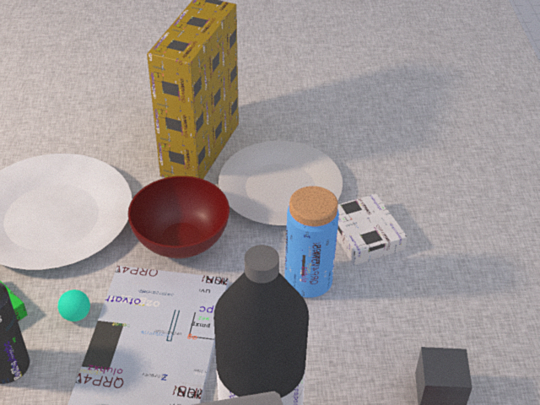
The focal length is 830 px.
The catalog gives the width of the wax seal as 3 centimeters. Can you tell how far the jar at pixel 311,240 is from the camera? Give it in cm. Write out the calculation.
True size ≈ 6.1 cm
Edges: (286, 240), (336, 242)
Size in the image = √((336 - 286)² + (242 - 240)²) = 50 px
Distance = focal length · true size / size in the image = 830 · 6.1 / 50 = 101.3 cm
